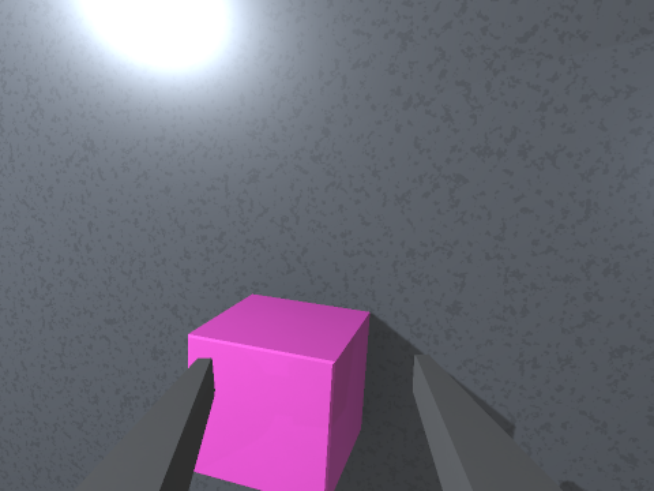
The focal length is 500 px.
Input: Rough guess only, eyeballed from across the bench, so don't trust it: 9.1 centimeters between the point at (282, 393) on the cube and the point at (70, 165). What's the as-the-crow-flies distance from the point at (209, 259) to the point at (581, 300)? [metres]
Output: 0.169
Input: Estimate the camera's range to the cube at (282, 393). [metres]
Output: 0.183
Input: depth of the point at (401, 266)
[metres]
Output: 0.222
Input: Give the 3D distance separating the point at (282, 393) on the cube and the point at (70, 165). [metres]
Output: 0.175
